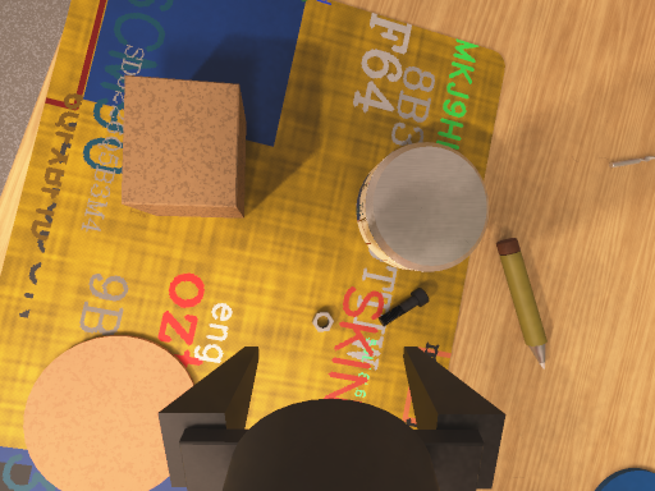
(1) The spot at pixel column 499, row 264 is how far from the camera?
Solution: 29.5 centimetres
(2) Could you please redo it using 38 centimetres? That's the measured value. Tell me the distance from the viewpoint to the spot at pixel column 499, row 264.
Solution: 38 centimetres
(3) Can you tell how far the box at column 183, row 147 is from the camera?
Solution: 25.9 centimetres
